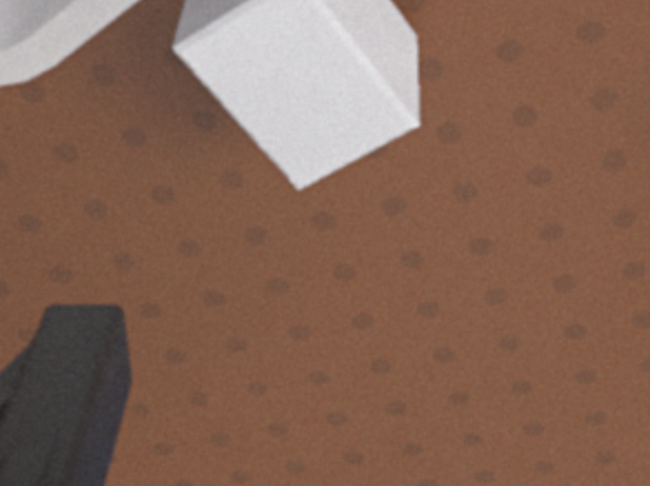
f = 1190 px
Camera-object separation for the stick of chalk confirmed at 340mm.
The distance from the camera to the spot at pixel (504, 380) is 280mm.
